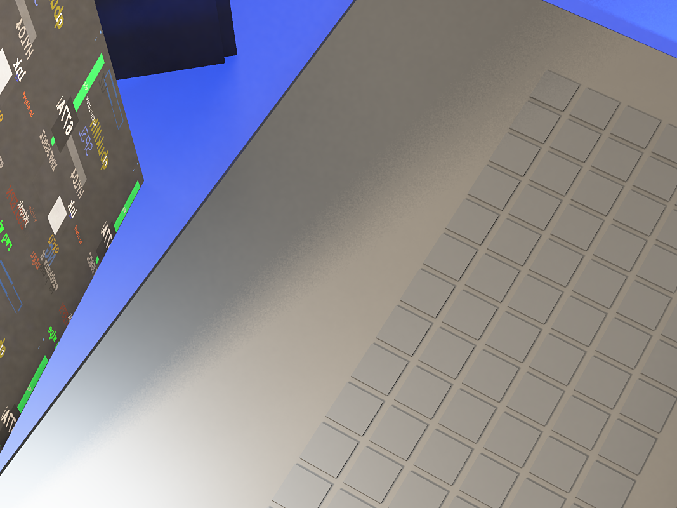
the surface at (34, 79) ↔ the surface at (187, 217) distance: 13 cm.
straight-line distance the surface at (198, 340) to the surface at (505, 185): 14 cm.
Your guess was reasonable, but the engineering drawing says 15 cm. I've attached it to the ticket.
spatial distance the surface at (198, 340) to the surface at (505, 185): 15 cm.
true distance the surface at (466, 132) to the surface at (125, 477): 21 cm.
